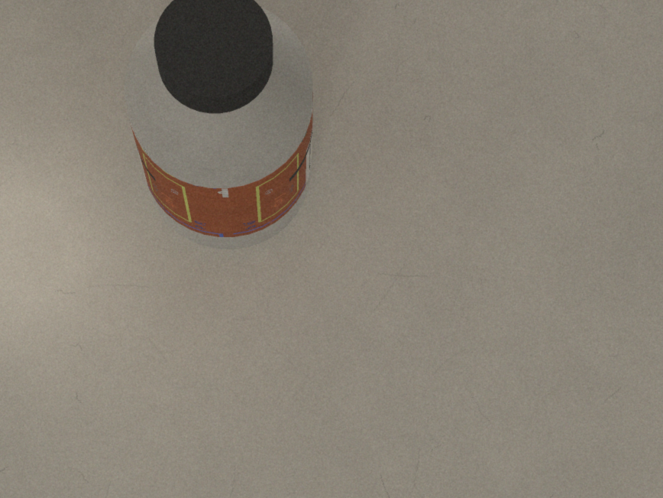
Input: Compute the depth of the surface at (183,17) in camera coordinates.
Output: 48.5 centimetres
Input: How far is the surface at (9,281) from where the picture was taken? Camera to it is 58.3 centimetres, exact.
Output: 58.3 centimetres
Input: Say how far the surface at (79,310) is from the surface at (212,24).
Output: 13.1 centimetres
